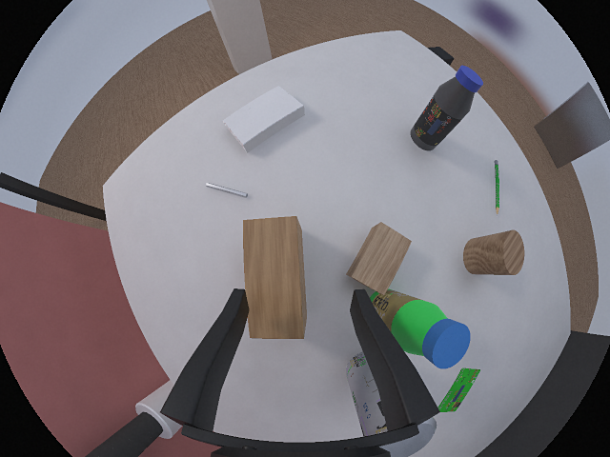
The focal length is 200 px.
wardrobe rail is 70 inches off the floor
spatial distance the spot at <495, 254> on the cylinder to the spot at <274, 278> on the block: 9 inches.
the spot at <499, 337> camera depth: 7 inches.
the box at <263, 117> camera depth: 9 inches.
